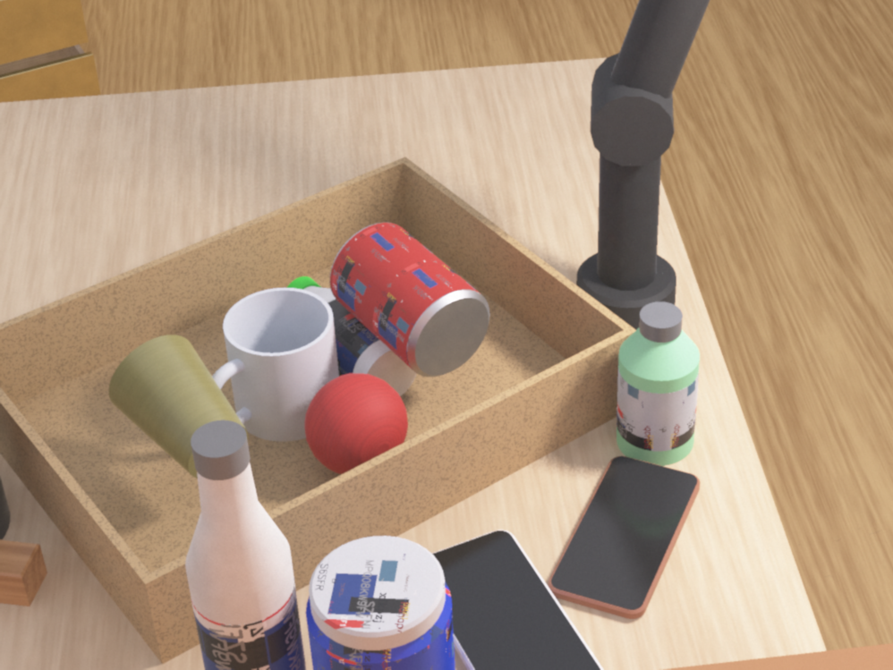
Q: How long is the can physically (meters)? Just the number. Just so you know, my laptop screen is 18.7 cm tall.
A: 0.126
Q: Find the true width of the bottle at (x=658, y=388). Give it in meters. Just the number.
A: 0.056
